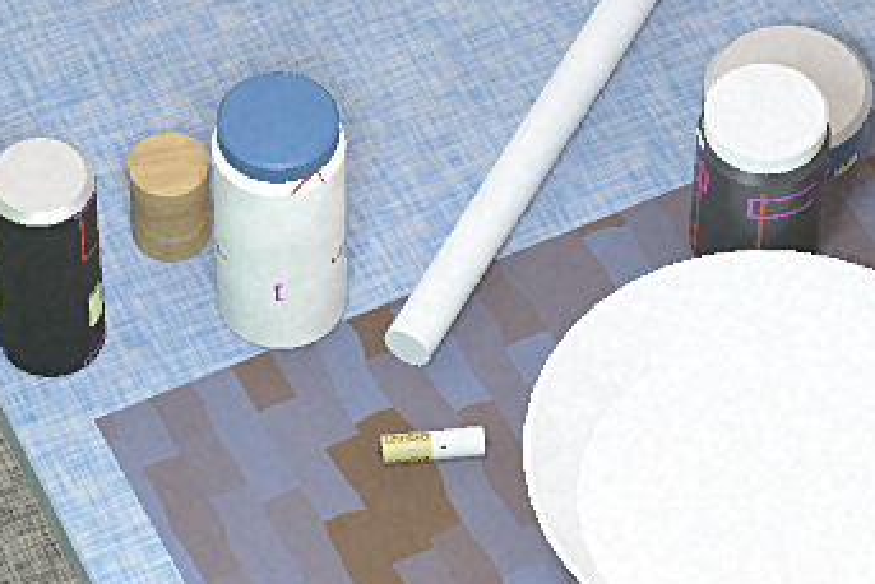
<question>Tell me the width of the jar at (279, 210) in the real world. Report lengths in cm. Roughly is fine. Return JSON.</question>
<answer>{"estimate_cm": 6}</answer>
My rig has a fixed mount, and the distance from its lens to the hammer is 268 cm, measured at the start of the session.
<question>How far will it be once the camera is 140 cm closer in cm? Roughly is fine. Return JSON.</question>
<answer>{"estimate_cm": 128}</answer>
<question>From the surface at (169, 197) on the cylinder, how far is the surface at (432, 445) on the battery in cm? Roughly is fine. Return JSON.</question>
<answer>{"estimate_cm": 18}</answer>
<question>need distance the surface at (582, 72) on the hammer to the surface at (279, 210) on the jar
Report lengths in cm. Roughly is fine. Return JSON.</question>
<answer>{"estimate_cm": 24}</answer>
